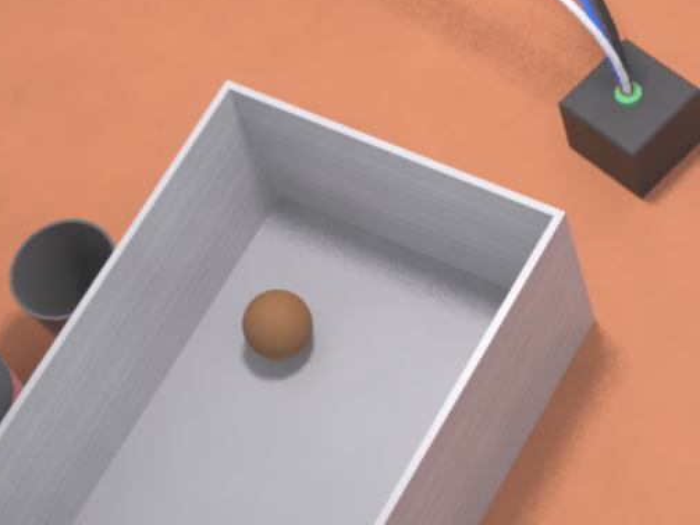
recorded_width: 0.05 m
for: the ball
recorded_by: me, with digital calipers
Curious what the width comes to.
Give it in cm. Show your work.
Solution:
Actual span ≈ 5.0 cm (your figure)
There's nothing to calculate: the width is 5.0 cm.
